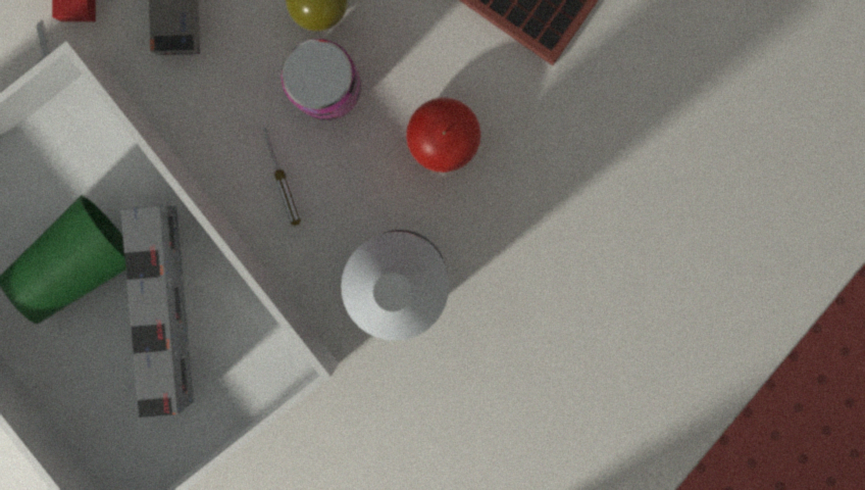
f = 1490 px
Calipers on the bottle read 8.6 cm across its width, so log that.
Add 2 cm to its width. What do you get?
10.6 cm
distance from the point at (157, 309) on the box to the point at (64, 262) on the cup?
about 9.8 cm
